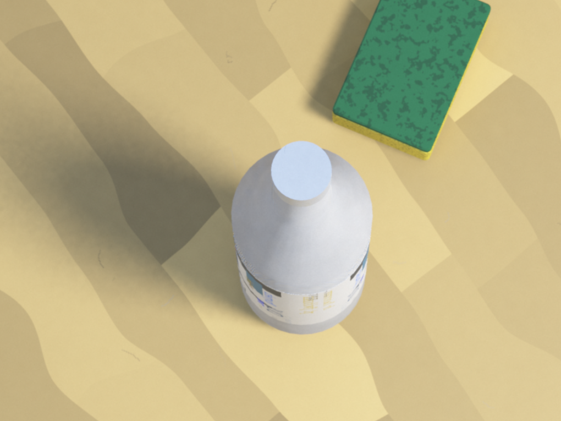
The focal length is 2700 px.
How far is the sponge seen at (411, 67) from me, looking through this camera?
1.62 meters

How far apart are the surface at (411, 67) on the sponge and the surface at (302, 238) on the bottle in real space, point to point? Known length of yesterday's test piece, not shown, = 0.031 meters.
0.25 meters

